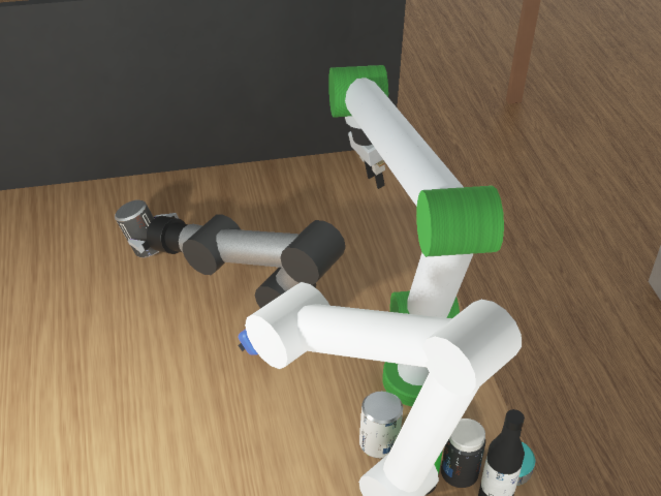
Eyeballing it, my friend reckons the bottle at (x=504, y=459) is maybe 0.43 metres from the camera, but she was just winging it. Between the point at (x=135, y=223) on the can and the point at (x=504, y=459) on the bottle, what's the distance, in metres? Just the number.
0.93
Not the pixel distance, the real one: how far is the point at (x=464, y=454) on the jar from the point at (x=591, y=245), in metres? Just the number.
2.11
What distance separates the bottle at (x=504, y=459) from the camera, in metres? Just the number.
1.56
